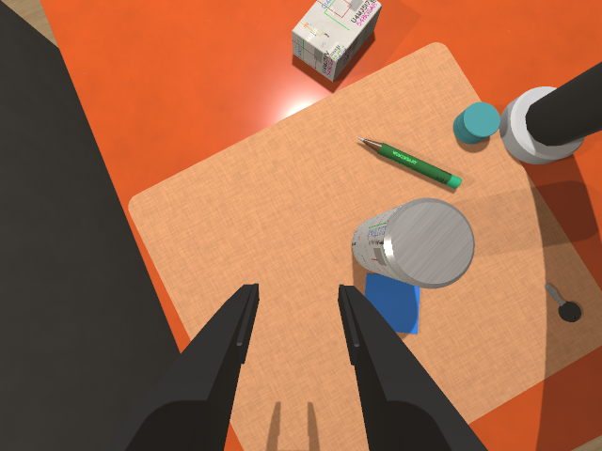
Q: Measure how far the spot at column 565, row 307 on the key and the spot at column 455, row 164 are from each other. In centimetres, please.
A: 20.6 cm
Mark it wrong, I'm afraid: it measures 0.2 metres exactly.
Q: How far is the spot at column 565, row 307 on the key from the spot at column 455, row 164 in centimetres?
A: 20 cm
